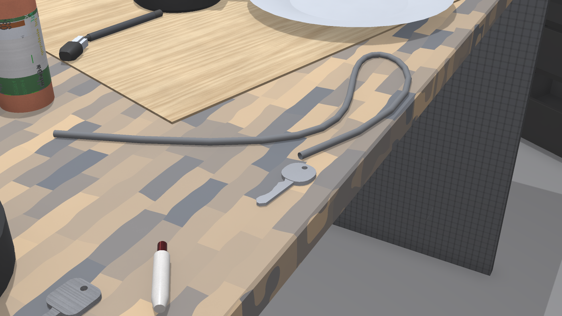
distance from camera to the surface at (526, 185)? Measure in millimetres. That's 1586 millimetres.
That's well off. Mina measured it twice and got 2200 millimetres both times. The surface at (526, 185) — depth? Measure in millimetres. That's 2200 millimetres.
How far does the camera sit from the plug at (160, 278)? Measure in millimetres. 498 millimetres from the camera.
